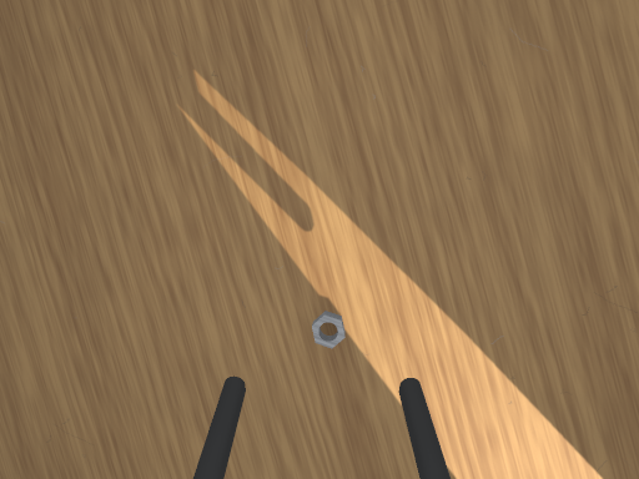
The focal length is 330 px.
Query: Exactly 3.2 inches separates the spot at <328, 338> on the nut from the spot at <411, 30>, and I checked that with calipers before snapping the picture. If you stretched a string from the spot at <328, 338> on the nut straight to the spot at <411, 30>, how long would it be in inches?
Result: 3.2 inches
